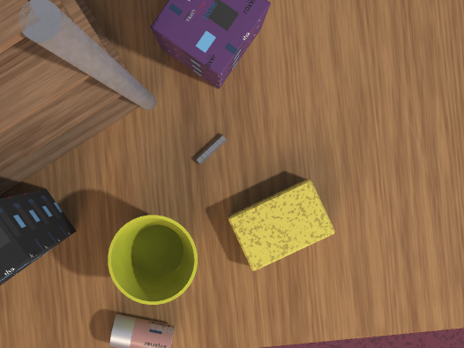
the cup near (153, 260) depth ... 40.6 inches
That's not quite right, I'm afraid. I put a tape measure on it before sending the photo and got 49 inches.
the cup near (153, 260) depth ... 49 inches
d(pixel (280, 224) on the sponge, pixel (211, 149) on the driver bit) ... 5 inches
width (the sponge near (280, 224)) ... 2.9 inches
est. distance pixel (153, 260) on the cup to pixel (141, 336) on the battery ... 3.7 inches
